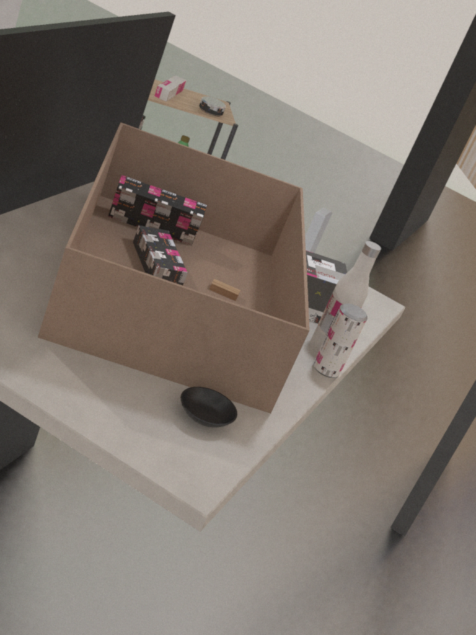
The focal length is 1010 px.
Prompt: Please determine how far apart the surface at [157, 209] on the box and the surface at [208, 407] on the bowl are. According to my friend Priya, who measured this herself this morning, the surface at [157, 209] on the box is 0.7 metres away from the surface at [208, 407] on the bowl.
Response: 0.7 metres

